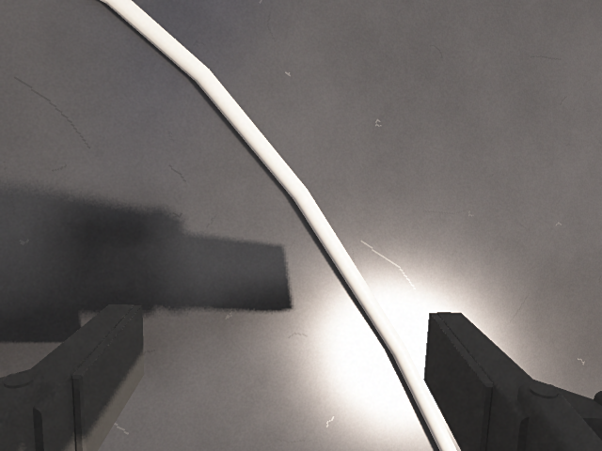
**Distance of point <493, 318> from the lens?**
8 inches

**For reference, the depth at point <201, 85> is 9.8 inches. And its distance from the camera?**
9.8 inches

